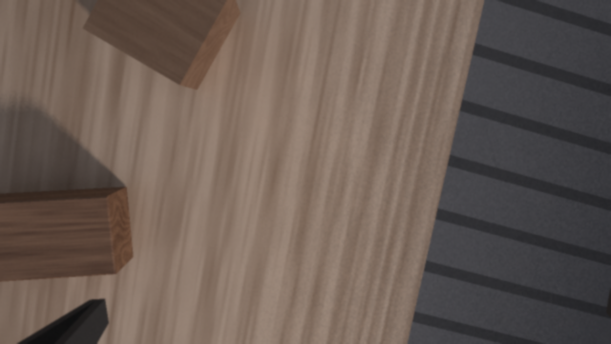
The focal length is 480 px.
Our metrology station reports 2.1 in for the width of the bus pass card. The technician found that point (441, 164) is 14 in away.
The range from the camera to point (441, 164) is 14 in.
